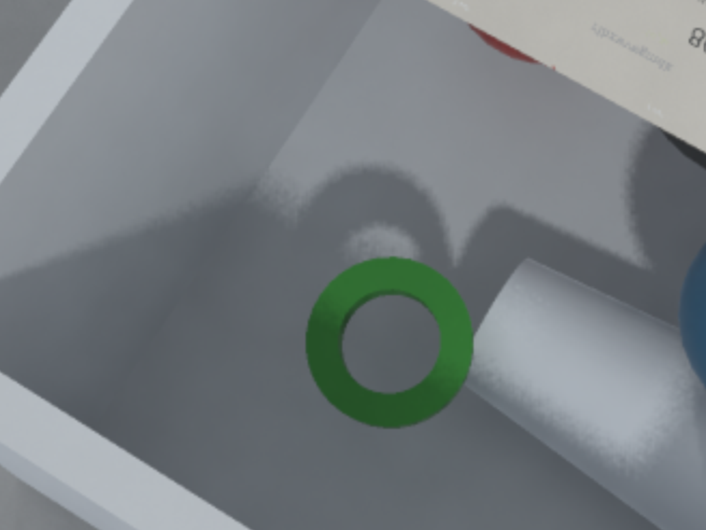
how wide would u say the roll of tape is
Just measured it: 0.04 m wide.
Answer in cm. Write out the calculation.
Real size = 4.0 cm (your figure)
No estimate is needed, so the answer is 4.0 cm.
